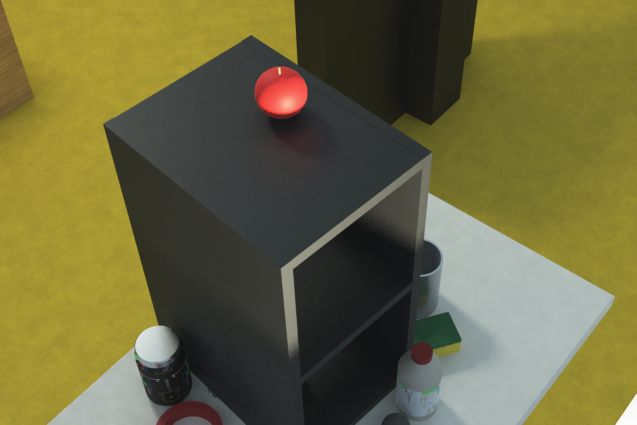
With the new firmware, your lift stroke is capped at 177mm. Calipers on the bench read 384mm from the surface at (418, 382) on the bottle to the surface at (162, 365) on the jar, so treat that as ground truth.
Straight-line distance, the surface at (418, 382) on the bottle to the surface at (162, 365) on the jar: 384mm.
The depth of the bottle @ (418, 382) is 1347mm.
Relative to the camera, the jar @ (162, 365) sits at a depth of 1368mm.
